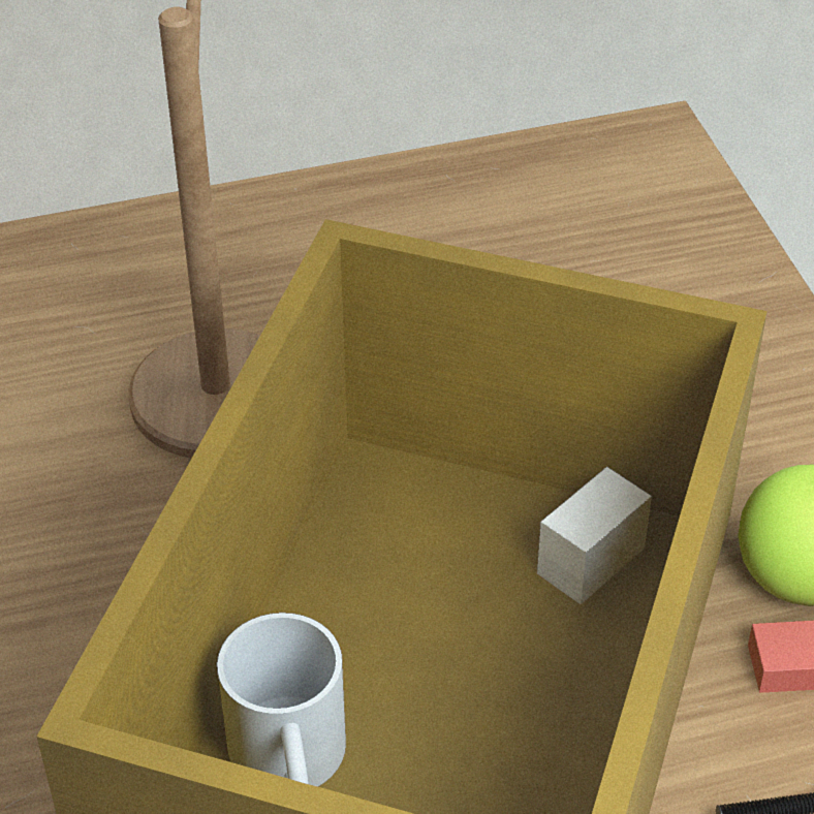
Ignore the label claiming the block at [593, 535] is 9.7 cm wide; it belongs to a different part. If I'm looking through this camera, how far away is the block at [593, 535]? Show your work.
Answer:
Real span ≈ 7.8 cm
Edges: (544, 578), (643, 490)
Span in the image = sqrt((643 - 544)^2 + (578 - 490)^2) = 132 px
Focal length ≈ 1850 px
Depth = focal length * real span / span in the image = 1850 * 7.8 / 132 = 109.3 cm
